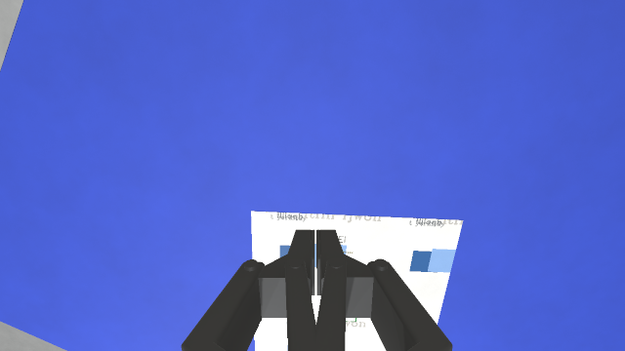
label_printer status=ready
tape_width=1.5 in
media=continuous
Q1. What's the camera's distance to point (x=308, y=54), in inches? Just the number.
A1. 9.4

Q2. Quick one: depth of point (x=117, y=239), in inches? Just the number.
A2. 11.8

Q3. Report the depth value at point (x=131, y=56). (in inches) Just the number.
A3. 9.5

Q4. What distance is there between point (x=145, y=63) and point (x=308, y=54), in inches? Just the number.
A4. 5.3

